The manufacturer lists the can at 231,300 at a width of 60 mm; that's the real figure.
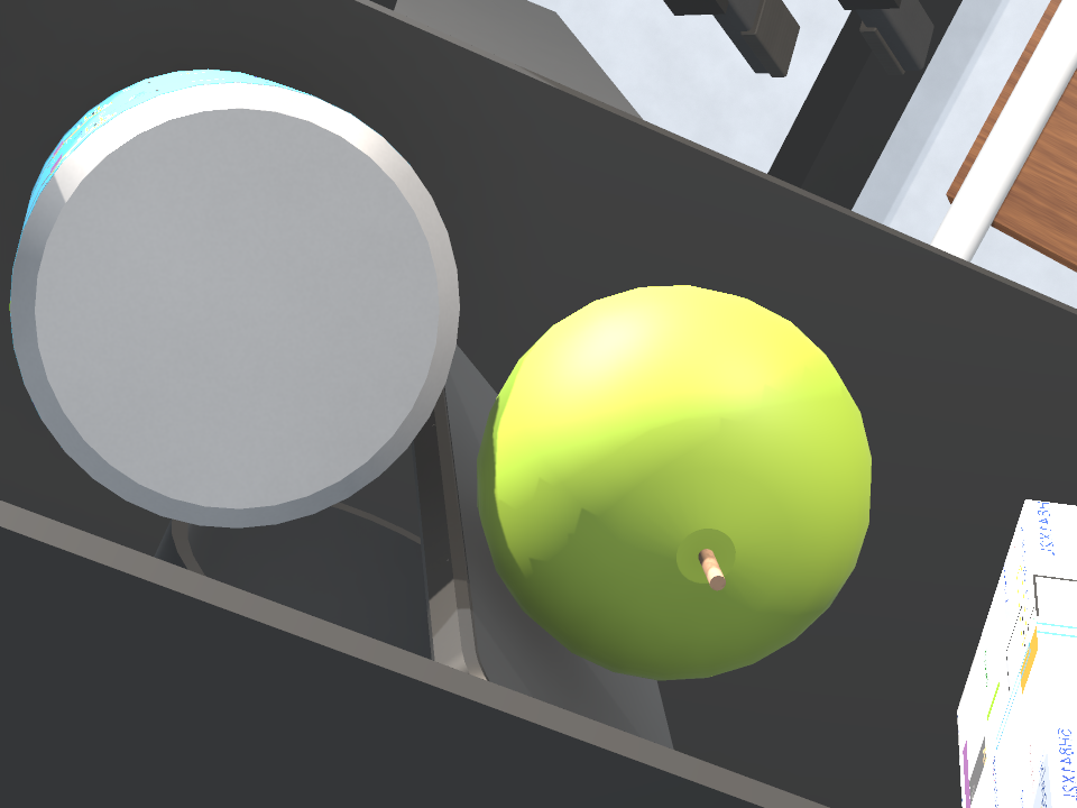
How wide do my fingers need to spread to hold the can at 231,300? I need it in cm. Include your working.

Physical span ≈ 6.0 cm (given)
Answer: 6.0 cm
